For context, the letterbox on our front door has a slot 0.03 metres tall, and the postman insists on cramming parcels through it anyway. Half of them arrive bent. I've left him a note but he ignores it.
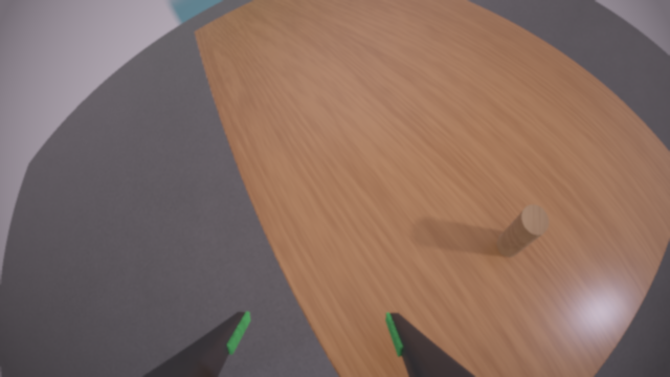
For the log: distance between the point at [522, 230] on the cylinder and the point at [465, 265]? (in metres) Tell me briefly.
approx 0.06 metres
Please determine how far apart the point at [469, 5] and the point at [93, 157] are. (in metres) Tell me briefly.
About 2.89 metres apart.
